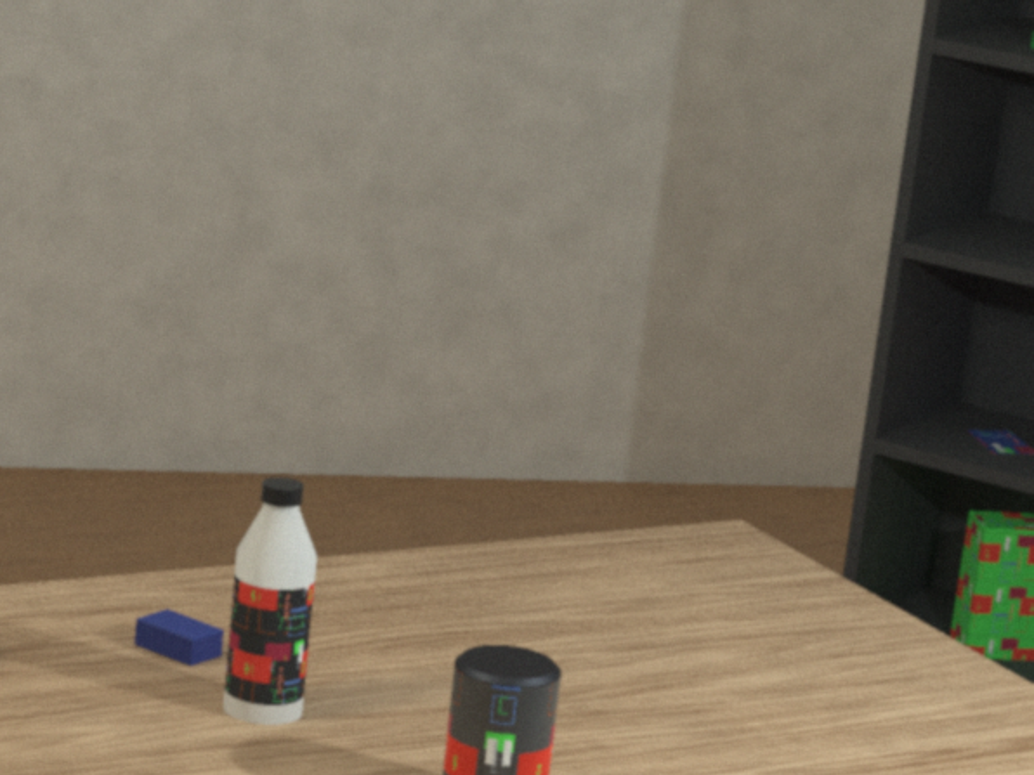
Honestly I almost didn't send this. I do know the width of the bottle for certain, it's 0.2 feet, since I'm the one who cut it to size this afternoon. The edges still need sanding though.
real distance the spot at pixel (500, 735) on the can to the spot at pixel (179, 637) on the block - 1.2 feet
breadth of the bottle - 0.2 feet
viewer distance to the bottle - 9.6 feet
